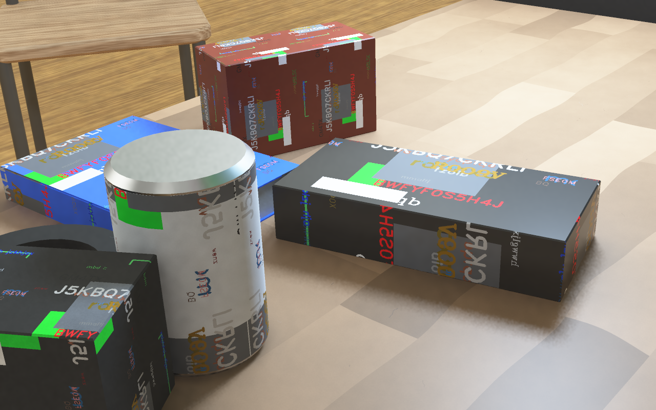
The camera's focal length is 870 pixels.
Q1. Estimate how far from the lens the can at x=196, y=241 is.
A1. 40.8 centimeters.

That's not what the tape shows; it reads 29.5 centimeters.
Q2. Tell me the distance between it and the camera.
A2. 29.5 centimeters.

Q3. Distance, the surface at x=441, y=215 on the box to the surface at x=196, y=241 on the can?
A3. 11.9 centimeters.

